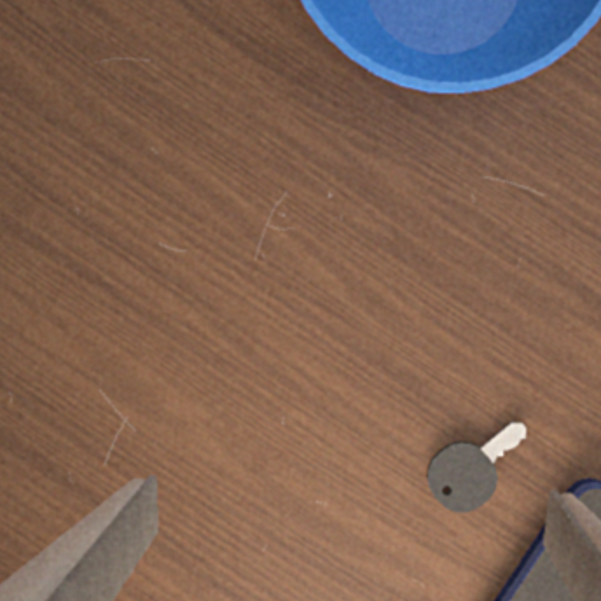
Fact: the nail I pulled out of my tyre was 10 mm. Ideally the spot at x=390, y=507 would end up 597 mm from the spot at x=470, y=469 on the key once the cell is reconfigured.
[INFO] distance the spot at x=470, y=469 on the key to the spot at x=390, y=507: 36 mm.
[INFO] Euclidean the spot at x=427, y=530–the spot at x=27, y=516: 164 mm.
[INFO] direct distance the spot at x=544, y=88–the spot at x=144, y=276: 178 mm.
